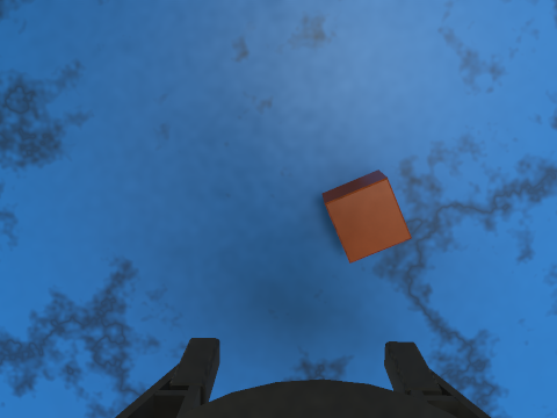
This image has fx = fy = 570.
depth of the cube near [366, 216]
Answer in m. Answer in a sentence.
The range from the camera to the cube near [366, 216] is 0.209 m.
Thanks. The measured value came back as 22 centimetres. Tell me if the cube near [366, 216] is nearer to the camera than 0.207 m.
No.
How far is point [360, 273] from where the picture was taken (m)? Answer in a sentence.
The camera is separated from point [360, 273] by 0.252 m.
